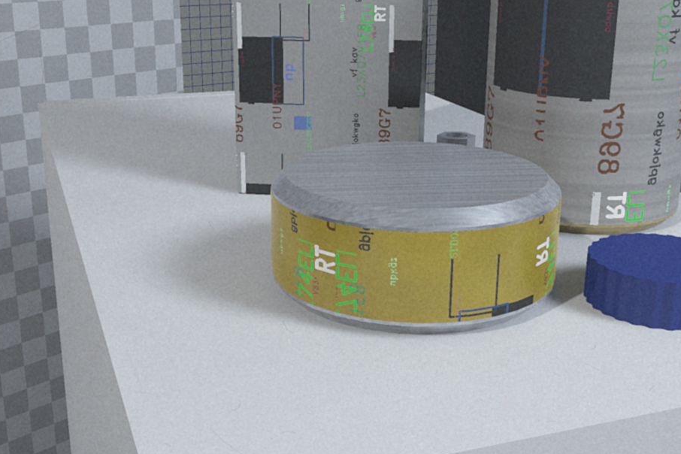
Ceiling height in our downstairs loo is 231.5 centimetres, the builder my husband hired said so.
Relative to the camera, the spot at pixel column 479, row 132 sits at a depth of 48.9 centimetres.
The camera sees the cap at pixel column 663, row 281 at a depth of 24.8 centimetres.
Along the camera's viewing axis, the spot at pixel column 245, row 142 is 36.7 centimetres out.
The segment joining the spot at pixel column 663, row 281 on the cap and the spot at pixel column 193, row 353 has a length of 12.5 centimetres.
